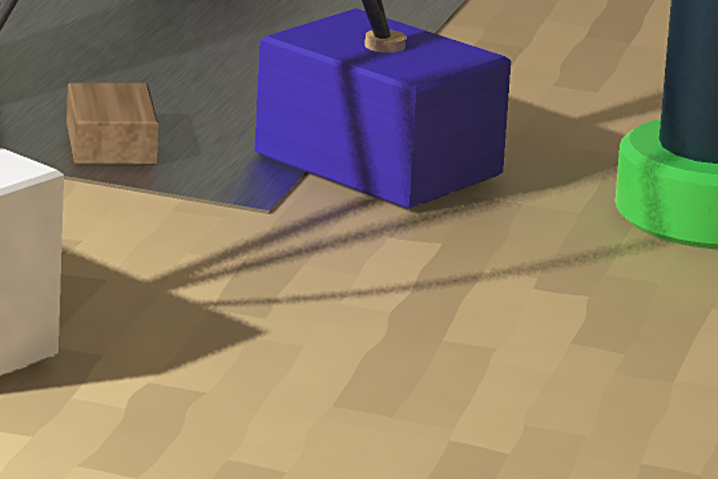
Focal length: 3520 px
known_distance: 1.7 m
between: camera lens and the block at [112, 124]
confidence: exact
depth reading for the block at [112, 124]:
1.7 m.
